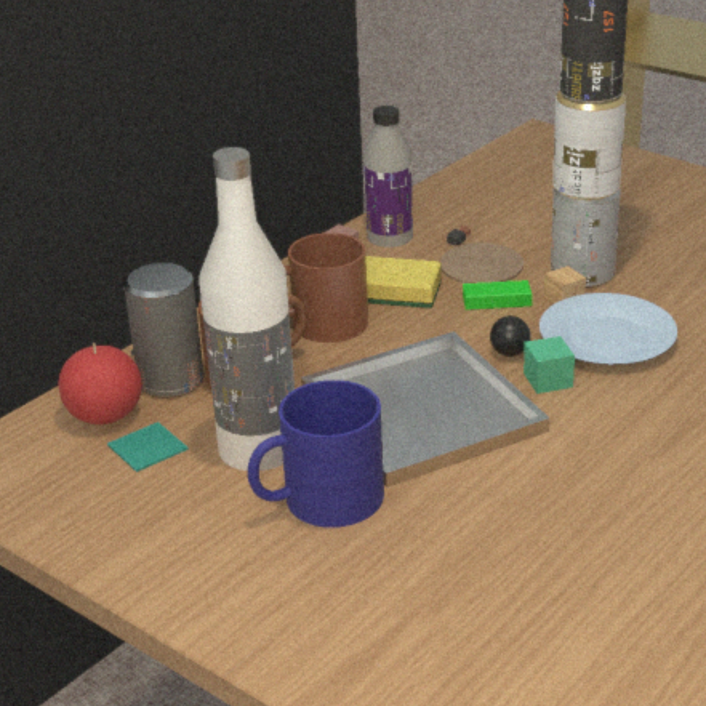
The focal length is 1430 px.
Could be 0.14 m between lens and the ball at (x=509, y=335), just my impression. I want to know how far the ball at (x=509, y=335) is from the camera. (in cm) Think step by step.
Actual span ≈ 4.1 cm
Endpoints: (495, 350), (524, 321)
Apparent span = sqrt((524 - 495)^2 + (350 - 321)^2) = 41 px
Distance = focal length * actual span / apparent span = 1430 * 4.1 / 41 = 143.0 cm
